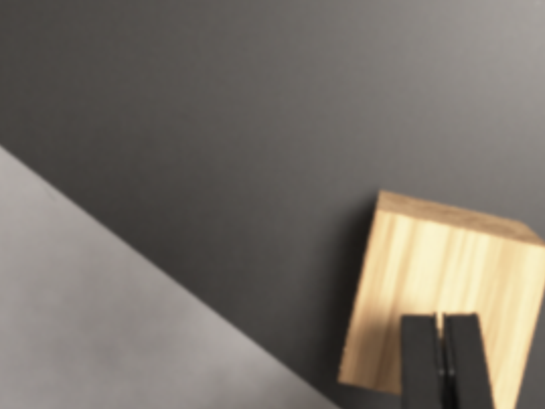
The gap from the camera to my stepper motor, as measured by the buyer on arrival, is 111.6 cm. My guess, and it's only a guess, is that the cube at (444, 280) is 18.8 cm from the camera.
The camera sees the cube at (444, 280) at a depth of 15.8 cm.
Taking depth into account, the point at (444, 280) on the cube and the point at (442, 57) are 6.8 cm apart.
